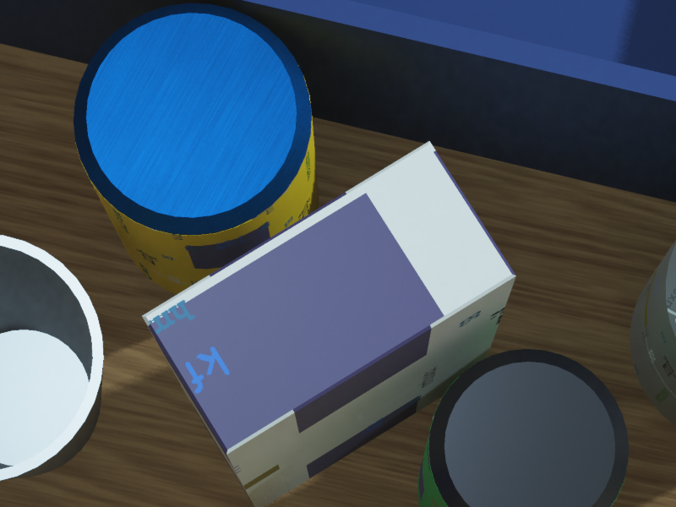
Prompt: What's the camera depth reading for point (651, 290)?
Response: 28.6 in

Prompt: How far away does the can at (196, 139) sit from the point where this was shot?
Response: 26.3 in

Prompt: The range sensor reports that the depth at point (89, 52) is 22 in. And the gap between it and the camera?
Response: 22 in

